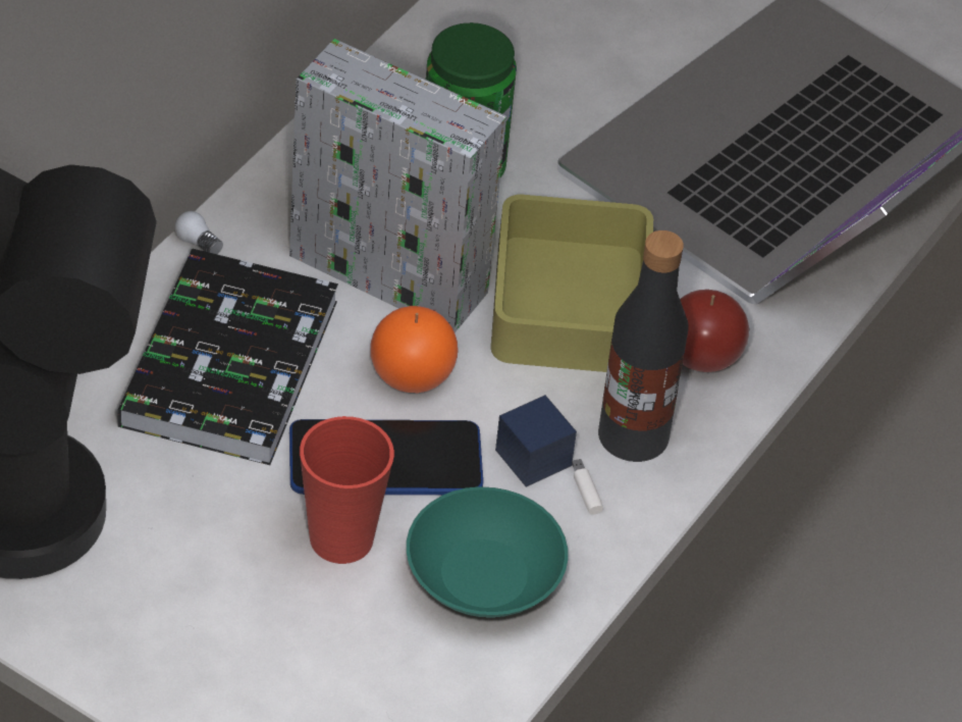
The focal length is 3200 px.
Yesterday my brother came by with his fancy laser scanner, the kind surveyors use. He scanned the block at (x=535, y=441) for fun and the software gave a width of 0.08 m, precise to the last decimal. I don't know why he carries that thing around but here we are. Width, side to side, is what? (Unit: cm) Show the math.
True size ≈ 8.0 cm (from the question)
Answer: 8.0 cm
